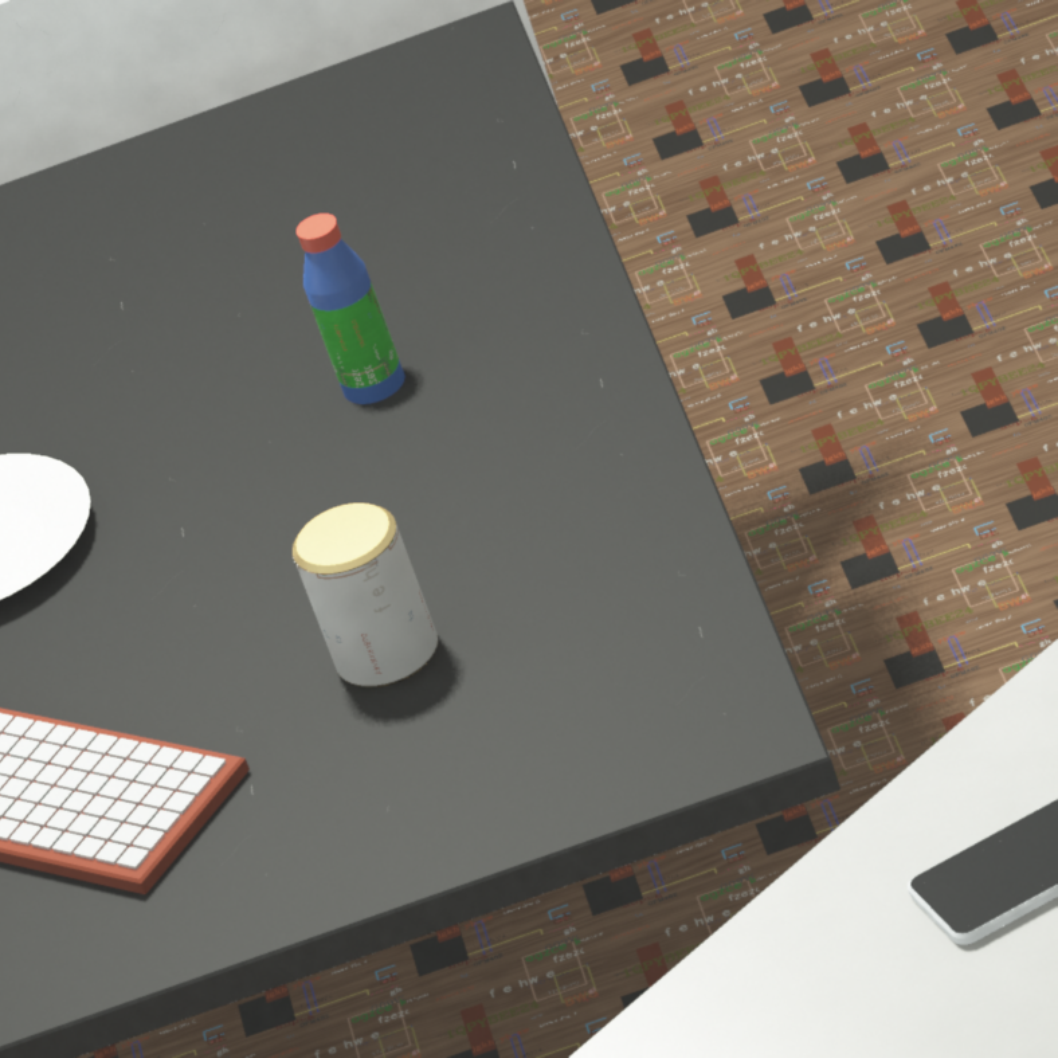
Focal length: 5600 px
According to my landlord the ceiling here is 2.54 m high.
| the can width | 0.07 m |
